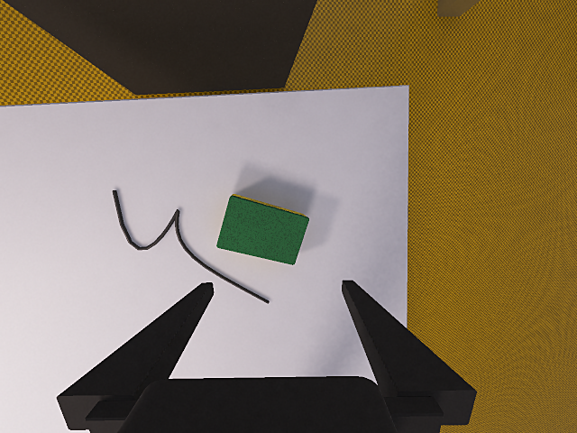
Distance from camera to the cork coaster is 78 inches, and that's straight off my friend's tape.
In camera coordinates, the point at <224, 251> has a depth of 11 inches.
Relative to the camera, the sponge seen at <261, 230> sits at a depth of 10 inches.
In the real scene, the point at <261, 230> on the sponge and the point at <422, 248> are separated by 61 inches, point to point.
